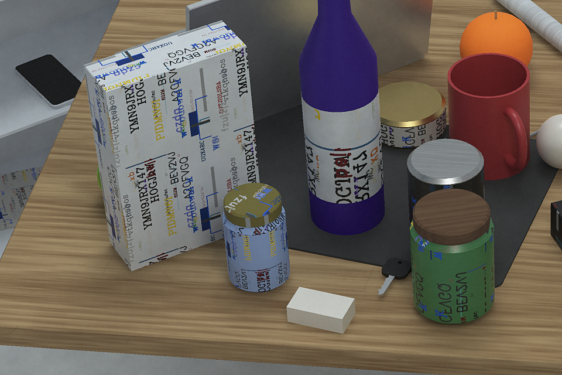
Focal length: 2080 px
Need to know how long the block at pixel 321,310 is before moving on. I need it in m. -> 0.06 meters
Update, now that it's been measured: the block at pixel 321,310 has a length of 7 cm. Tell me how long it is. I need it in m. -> 0.07 meters
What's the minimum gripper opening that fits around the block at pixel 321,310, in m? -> 0.04 meters
